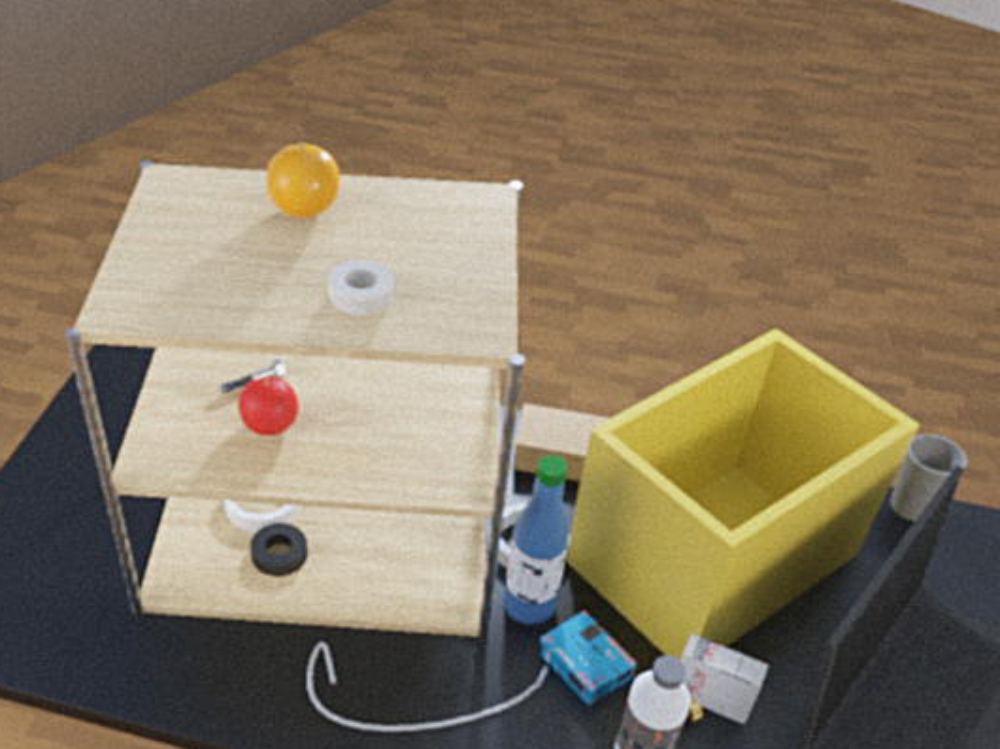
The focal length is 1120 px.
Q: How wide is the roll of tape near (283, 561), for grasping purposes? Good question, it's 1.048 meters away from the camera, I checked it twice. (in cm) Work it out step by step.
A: Distance from the camera = 104.8 cm, as given
Edges: (250, 549), (306, 549)
Size in the image = 306 - 250 = 56 px
Physical size = distance from the camera * size in the image / focal length = 104.8 * 56 / 1120 = 5.2 cm
